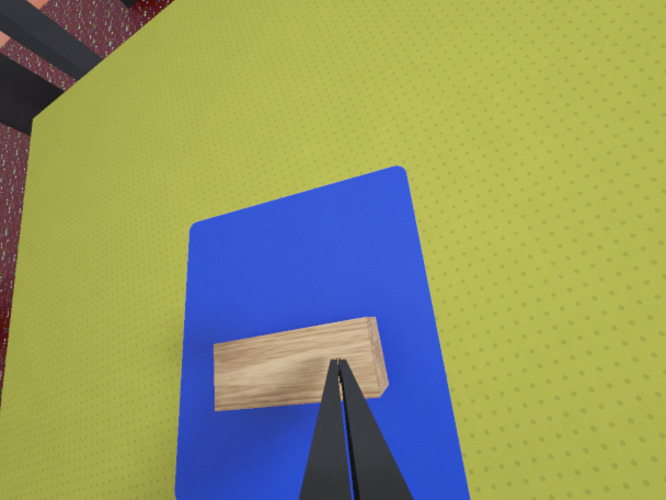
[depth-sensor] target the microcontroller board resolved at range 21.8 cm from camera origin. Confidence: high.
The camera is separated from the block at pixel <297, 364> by 21.5 cm.
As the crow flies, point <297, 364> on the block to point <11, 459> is 49 cm.
